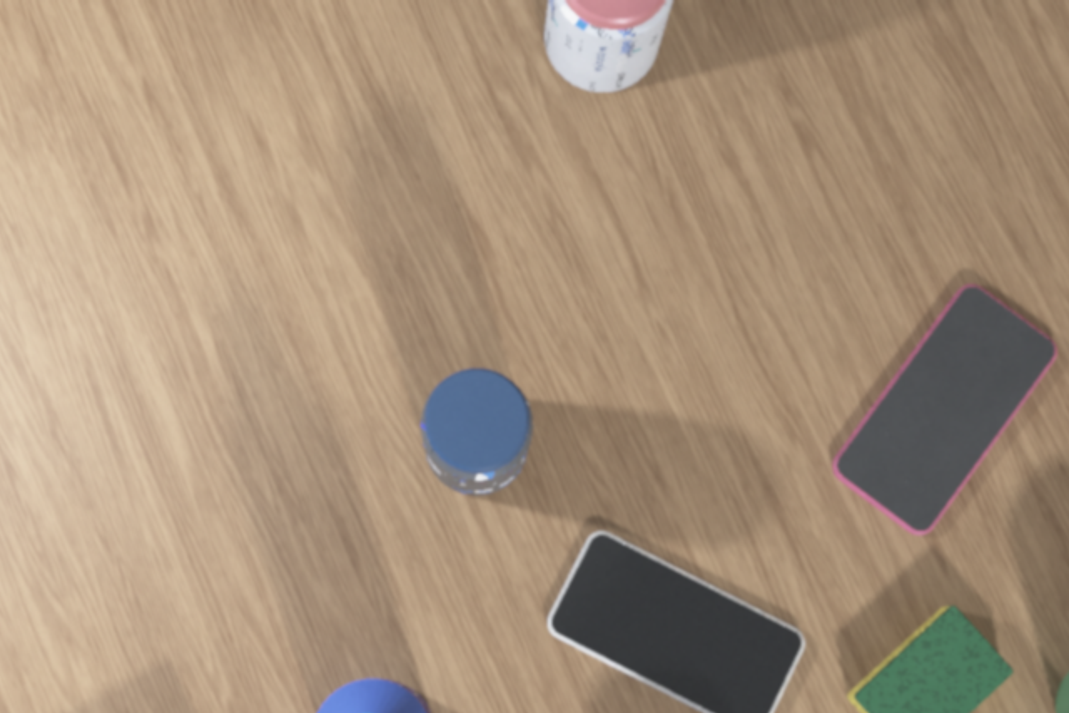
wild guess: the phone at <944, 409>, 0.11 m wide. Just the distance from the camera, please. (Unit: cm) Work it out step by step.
Real size ~ 7.5 cm
Edges: (897, 374), (993, 444)
Size in pixels = sqrt((993 - 897)**2 + (444 - 374)**2) = 119 px
Focal length ~ 1870 px
Depth = focal length * real size / size in pixels = 1870 * 7.5 / 119 = 117.9 cm
